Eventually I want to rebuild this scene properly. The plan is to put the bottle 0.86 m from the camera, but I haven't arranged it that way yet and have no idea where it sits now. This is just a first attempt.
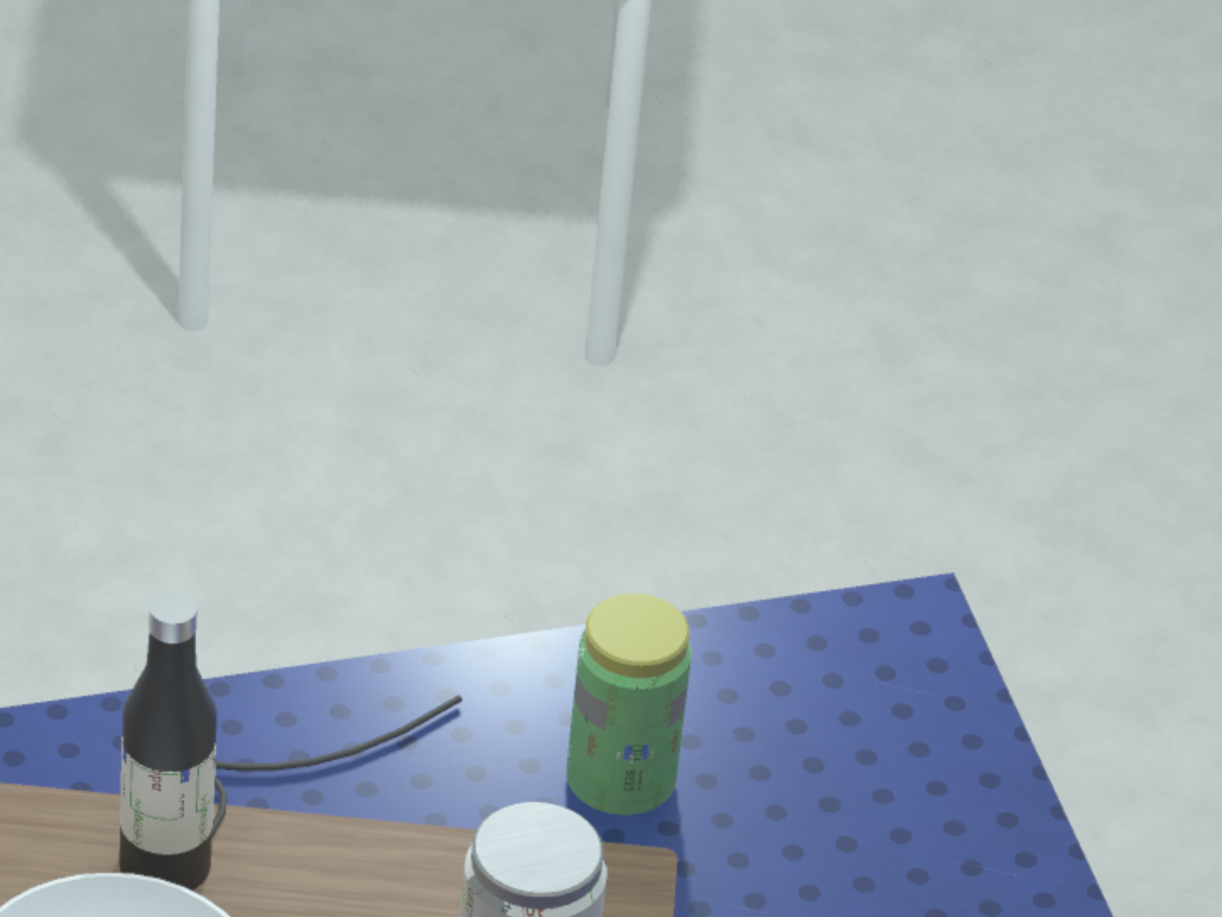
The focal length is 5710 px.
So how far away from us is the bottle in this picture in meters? 3.6 m.
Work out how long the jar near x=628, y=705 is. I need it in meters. 0.15 m.
